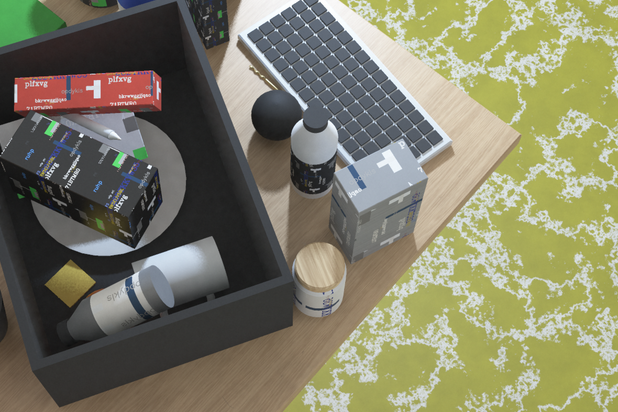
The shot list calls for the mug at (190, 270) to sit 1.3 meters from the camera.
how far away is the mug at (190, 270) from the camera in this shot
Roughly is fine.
Approximately 1.4 meters.
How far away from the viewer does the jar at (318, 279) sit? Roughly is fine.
Roughly 1.4 meters.
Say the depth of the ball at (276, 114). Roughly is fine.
The depth is 1.5 meters.
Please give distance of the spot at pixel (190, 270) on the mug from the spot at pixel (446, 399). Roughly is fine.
Approximately 1 meter.
